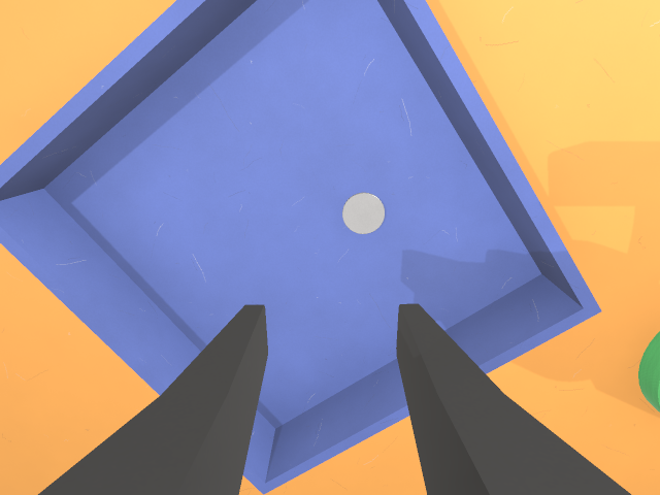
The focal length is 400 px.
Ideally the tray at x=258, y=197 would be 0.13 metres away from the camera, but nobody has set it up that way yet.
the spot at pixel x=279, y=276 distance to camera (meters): 0.24
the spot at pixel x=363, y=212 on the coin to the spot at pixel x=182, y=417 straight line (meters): 0.17
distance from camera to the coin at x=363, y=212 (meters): 0.223
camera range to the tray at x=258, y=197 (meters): 0.224
